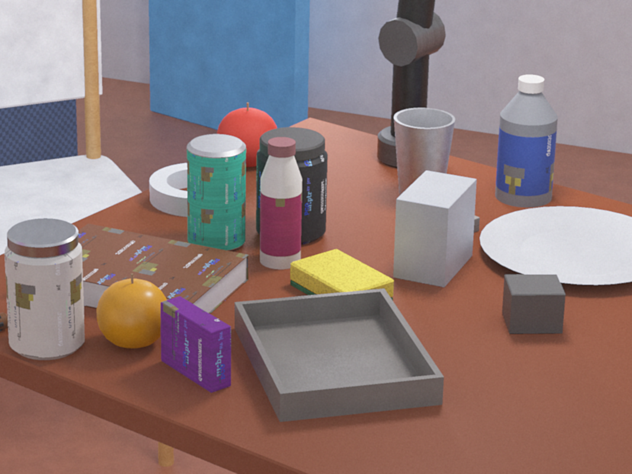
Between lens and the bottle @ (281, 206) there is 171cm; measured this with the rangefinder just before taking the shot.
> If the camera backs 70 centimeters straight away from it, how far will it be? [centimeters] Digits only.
241
